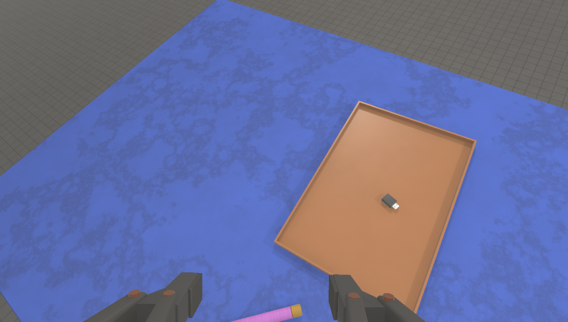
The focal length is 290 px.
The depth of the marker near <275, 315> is 374 millimetres.
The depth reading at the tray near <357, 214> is 440 millimetres.
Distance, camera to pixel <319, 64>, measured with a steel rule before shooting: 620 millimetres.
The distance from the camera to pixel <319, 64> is 620 millimetres.
